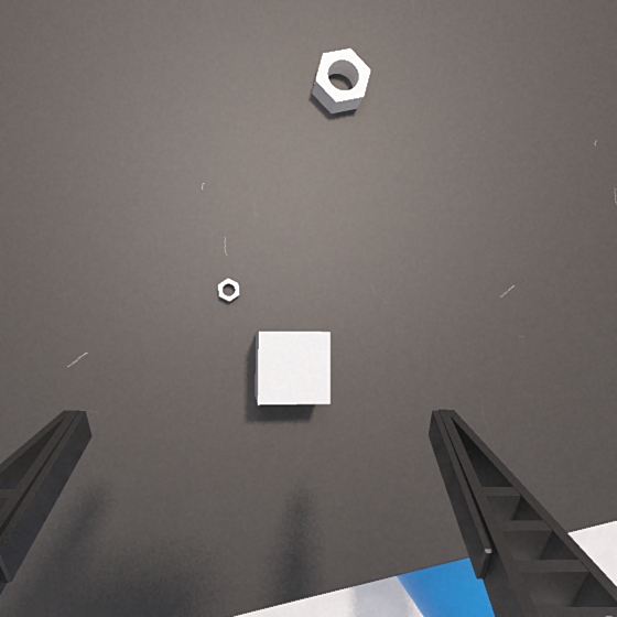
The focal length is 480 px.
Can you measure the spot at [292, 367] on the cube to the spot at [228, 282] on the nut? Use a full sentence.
The 3D distance between the spot at [292, 367] on the cube and the spot at [228, 282] on the nut comes to 5.7 cm.
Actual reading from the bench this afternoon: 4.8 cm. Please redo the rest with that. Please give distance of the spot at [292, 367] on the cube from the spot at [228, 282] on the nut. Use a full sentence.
Measured in 3D, the distance from the spot at [292, 367] on the cube to the spot at [228, 282] on the nut is 4.8 cm.
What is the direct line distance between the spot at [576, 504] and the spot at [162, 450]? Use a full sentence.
The distance from the spot at [576, 504] to the spot at [162, 450] is 19 cm.
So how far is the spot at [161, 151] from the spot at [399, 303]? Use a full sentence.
The 3D distance between the spot at [161, 151] and the spot at [399, 303] comes to 12.3 cm.
